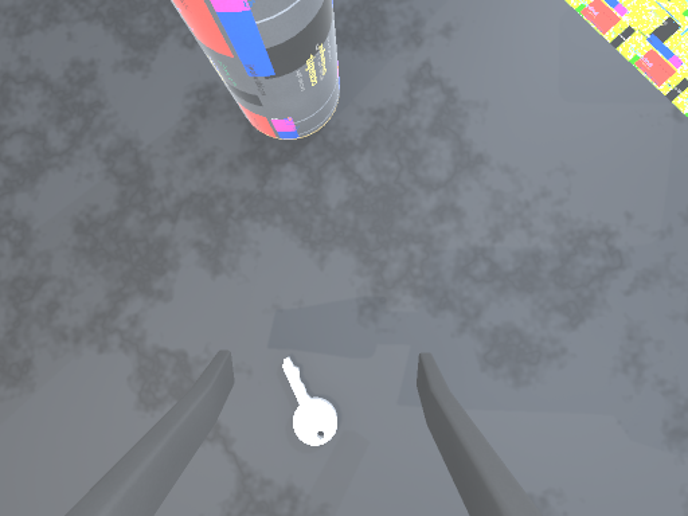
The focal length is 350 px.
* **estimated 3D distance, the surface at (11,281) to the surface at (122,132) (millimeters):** 98
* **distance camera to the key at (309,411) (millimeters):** 173
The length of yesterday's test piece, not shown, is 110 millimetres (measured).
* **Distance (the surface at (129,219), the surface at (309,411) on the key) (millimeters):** 137
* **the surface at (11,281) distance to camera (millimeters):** 188
